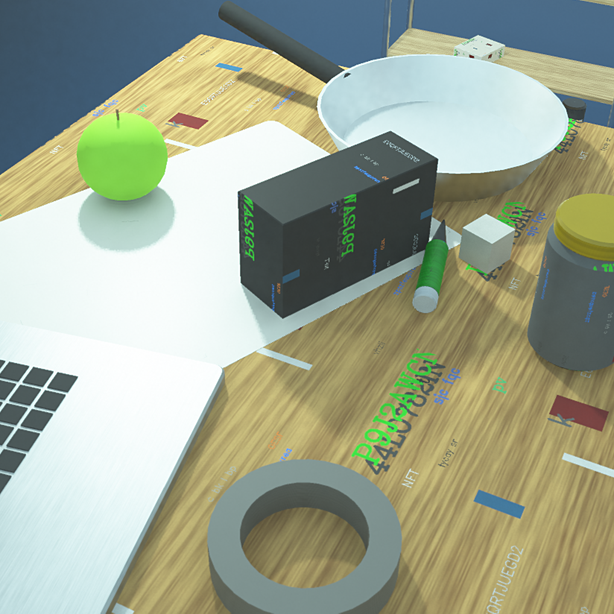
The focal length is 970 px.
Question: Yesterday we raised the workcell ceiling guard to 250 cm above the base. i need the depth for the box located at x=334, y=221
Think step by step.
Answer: Actual size: about 10.4 cm
Endpoints: (315, 160), (363, 279)
Apparent size = sqrt((363 - 315)^2 + (279 - 160)^2) = 128 px
Depth = focal length * actual size / apparent size = 970 * 10.4 / 128 = 78.8 cm
